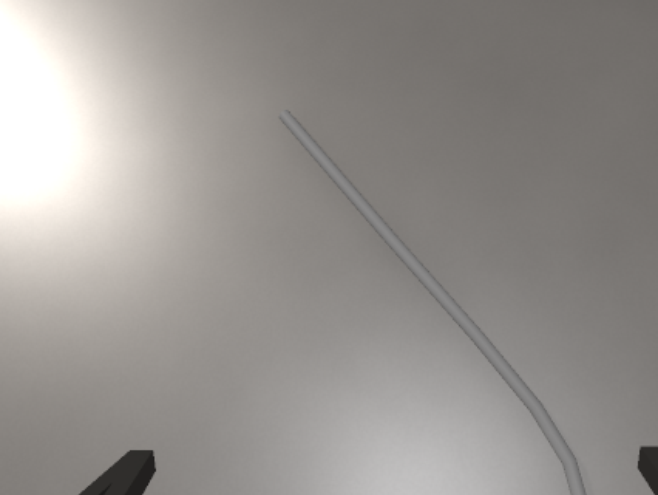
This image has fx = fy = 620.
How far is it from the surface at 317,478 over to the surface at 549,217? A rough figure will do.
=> 9 cm.
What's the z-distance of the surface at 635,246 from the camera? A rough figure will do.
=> 15 cm.
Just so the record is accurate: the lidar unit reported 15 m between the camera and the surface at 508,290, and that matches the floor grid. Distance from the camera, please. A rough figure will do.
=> 15 m can't be right. It looks like about 15 cm.
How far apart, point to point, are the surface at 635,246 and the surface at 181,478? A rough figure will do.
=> 13 cm.
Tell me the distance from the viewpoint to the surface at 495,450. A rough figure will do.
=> 14 cm.
